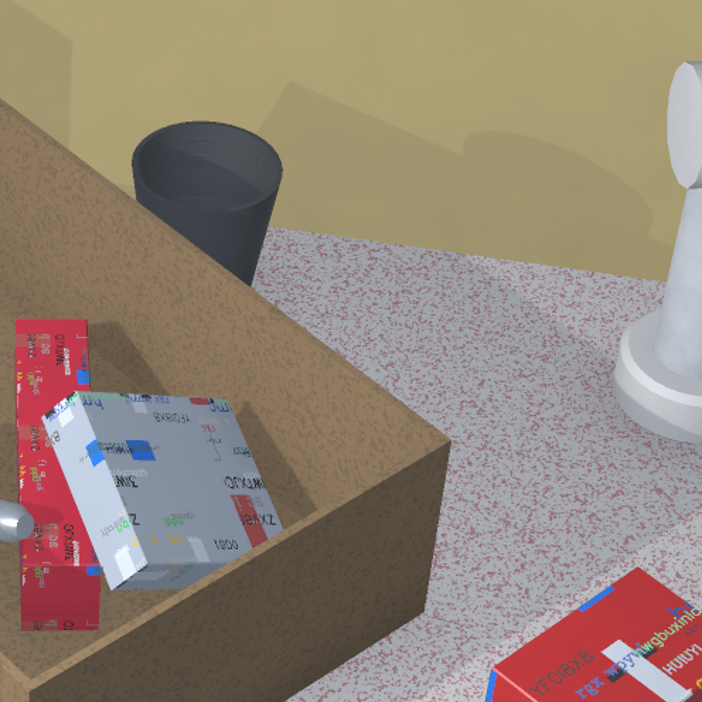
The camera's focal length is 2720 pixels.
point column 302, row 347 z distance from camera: 4.5 ft.
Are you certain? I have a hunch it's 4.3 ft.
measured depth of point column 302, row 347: 4.5 ft.
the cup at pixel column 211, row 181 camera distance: 5.1 ft.
